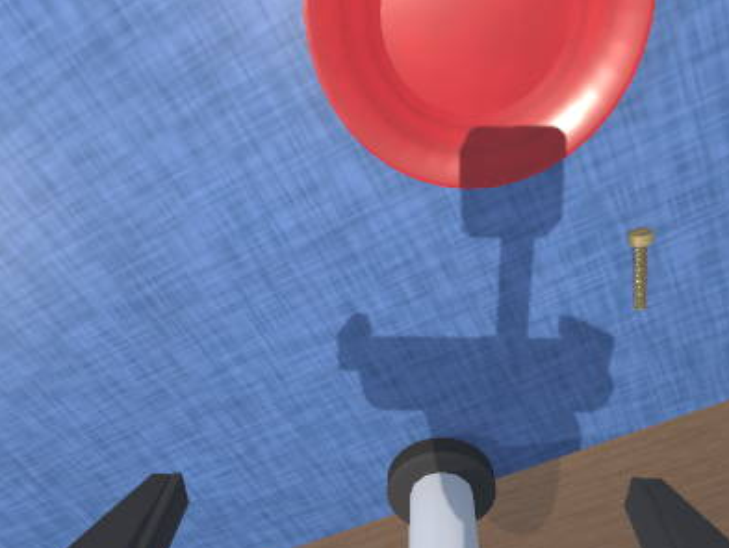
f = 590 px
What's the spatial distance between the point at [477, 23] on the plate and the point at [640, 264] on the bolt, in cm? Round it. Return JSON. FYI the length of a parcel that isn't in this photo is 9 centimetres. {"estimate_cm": 18}
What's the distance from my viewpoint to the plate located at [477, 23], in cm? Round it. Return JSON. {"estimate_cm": 34}
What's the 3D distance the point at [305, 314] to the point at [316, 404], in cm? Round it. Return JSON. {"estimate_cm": 8}
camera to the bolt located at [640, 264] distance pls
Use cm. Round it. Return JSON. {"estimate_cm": 38}
